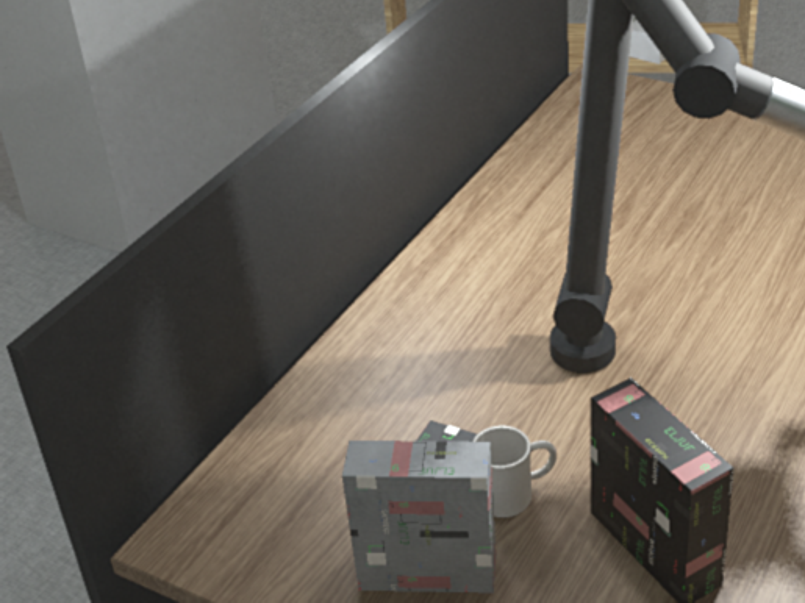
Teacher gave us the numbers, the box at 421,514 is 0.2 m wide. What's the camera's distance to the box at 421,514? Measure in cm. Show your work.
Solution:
Real size = 20.0 cm (given)
Opposite edges: (347, 516), (493, 516)
Apparent size = 493 - 347 = 146 px
Focal length ≈ 1340 px
Depth = focal length × real size / apparent size = 1340 × 20.0 / 146 = 183.6 cm
